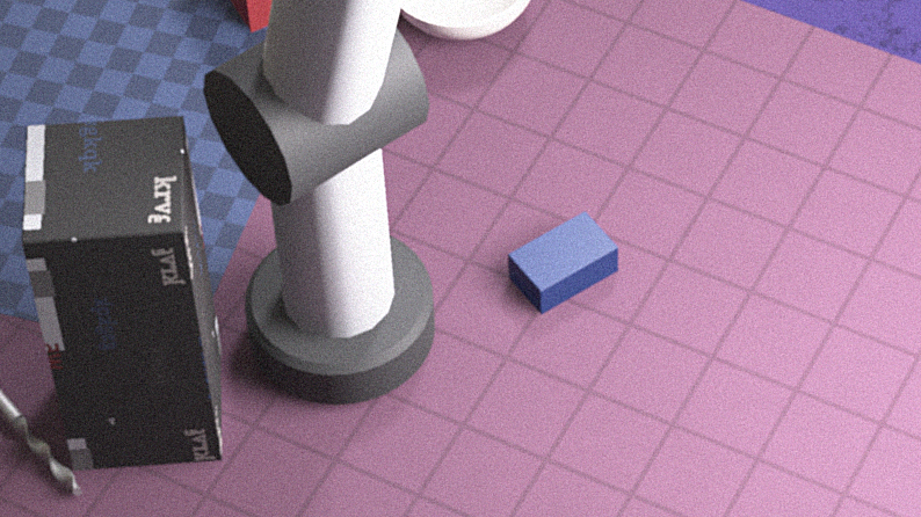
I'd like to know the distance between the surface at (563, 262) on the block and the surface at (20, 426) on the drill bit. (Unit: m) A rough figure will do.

Approx. 0.3 m.

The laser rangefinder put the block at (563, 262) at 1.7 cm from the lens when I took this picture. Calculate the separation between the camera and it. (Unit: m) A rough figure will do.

I think there's been a mix-up: it looks like 1.7 m, not 1.7 cm.

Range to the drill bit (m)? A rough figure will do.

Approx. 1.7 m.

